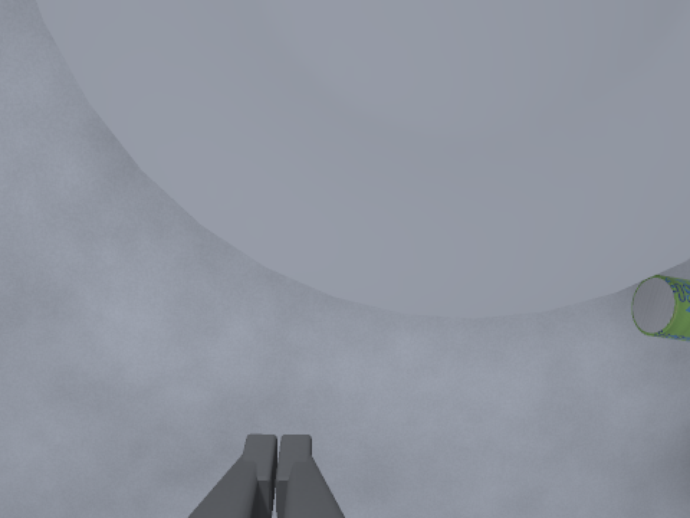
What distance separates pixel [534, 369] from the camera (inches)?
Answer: I'd estimate 7.6 in.
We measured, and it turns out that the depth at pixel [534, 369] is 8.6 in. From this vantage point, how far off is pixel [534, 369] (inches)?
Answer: 8.6 in from the camera.
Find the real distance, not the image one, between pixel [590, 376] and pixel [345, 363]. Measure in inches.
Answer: 4.1 in
